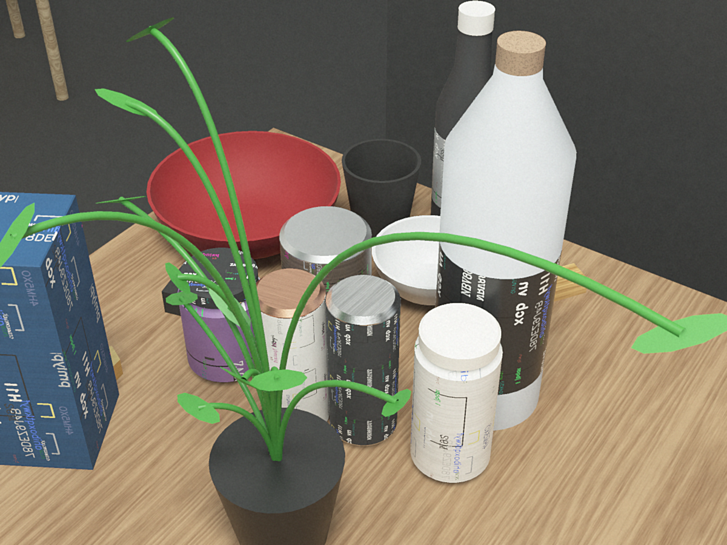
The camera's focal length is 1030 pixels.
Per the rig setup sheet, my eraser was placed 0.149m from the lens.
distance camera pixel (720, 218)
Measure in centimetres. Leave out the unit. 116.7
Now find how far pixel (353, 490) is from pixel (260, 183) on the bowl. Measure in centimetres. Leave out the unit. 39.1
